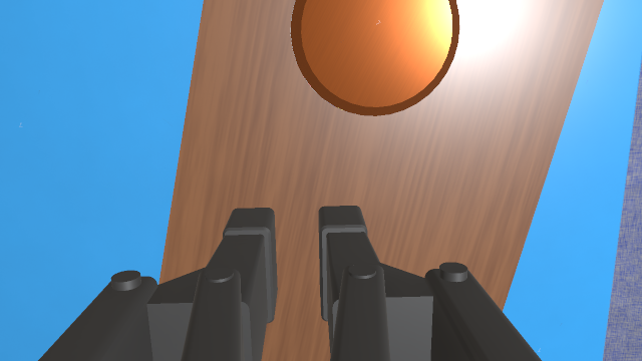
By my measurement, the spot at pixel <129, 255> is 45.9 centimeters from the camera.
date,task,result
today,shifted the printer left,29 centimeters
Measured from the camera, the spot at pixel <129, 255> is 45.9 centimeters away.
